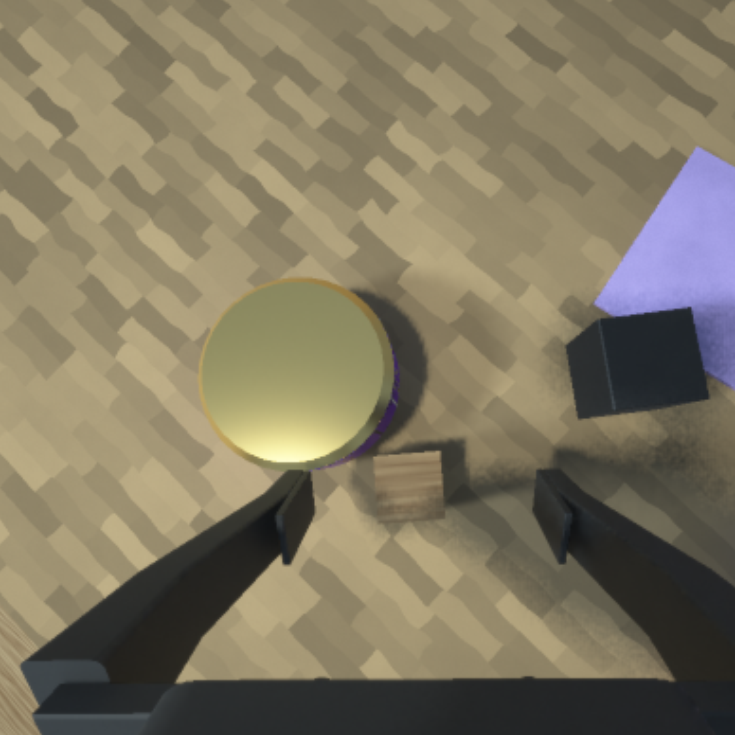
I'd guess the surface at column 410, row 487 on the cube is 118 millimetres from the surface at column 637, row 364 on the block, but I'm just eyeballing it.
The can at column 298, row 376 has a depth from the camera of 161 millimetres.
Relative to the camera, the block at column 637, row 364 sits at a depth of 133 millimetres.
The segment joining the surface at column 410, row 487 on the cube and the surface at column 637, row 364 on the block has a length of 104 millimetres.
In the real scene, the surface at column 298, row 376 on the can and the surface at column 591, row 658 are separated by 186 millimetres, point to point.
